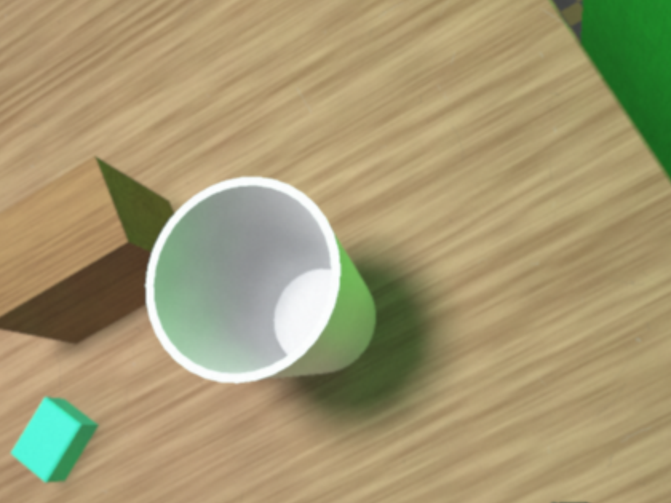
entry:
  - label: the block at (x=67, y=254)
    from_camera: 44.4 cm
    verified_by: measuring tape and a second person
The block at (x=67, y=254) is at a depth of 44.4 cm.
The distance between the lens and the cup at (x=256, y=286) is 46.1 cm.
